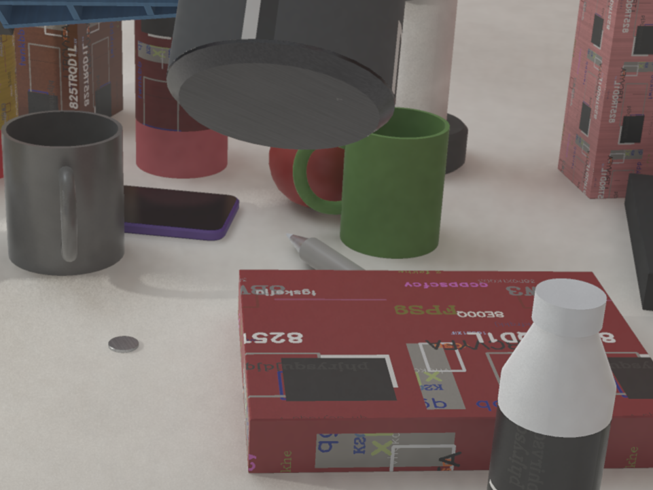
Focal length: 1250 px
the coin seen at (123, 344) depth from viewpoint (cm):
75
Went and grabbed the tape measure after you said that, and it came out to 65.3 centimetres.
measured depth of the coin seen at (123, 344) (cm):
65.3
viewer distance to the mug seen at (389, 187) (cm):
75.6
